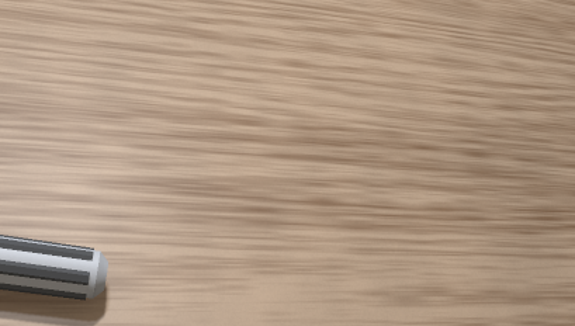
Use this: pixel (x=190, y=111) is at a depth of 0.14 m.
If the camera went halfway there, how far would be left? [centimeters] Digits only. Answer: 7
